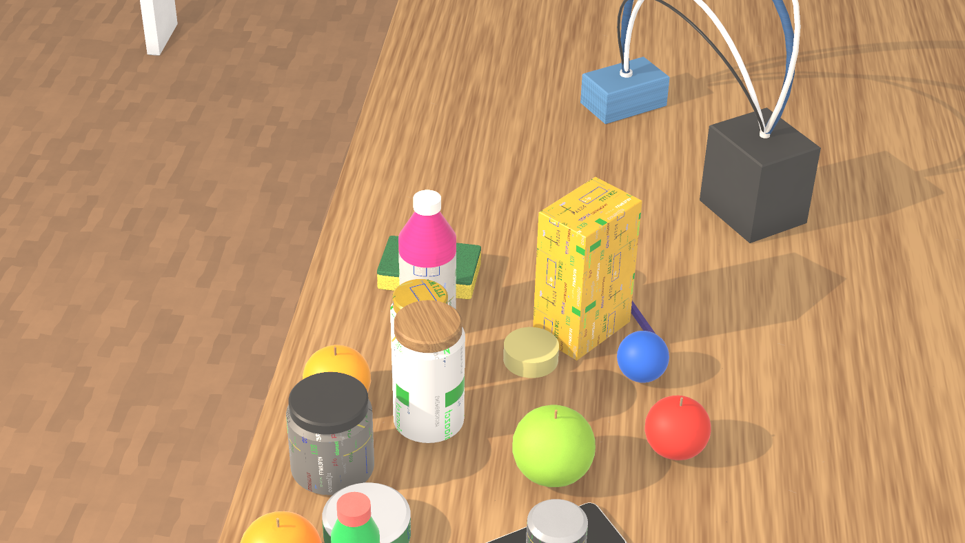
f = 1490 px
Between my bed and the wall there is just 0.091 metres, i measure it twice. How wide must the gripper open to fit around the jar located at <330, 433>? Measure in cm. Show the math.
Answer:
Distance from the camera ~ 145.7 cm
Opposite edges: (287, 435), (372, 431)
Span in pixels = sqrt((372 - 287)**2 + (435 - 431)**2) = 85 px
Physical span = distance from the camera * span in pixels / focal length = 145.7 * 85 / 1490 = 8.3 cm
